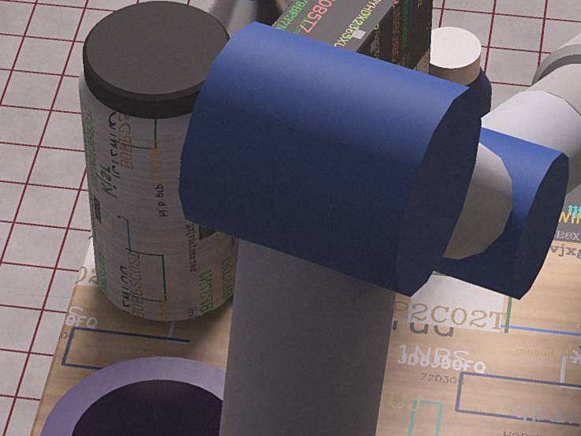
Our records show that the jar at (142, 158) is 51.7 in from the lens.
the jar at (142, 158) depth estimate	51.7 in
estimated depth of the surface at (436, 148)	32 in
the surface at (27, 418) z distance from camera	92.1 in
